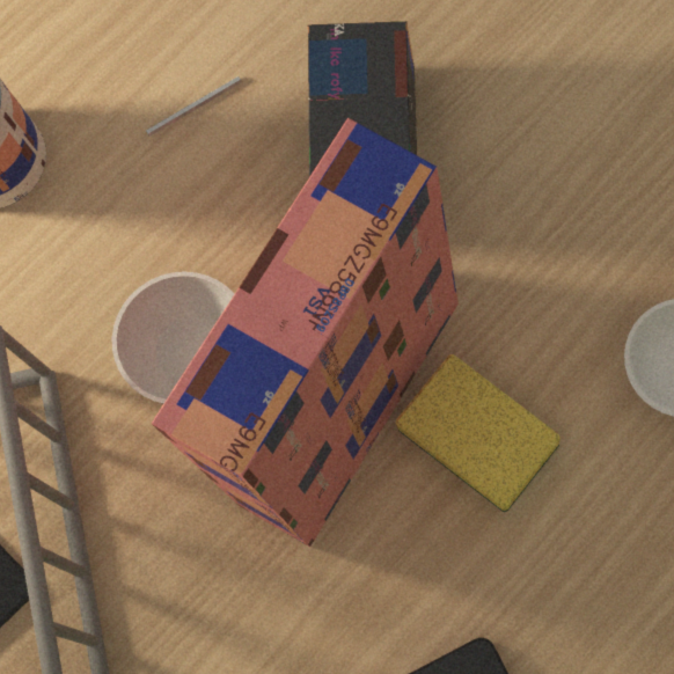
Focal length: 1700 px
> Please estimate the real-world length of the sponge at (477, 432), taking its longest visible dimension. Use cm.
9.3
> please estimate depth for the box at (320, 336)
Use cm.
86.4
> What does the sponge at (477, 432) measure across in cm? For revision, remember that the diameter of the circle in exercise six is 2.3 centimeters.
6.2
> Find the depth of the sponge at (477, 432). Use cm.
109.8
